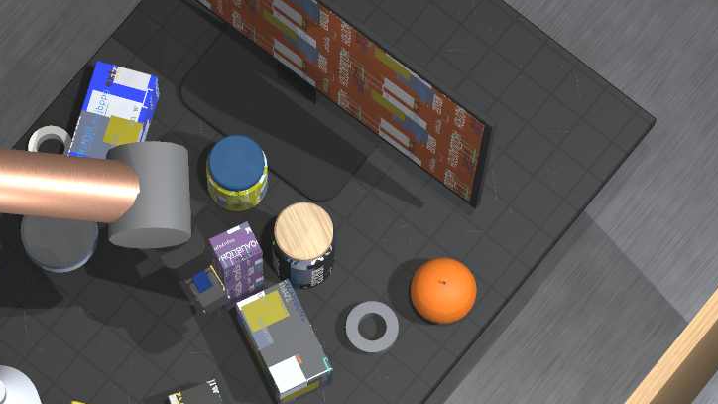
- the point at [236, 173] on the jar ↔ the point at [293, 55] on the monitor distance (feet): 0.5
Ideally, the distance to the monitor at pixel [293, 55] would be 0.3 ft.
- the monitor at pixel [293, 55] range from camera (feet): 11.9
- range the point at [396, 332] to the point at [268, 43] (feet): 1.1
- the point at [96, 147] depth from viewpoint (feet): 12.1
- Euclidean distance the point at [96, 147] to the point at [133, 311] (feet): 0.6
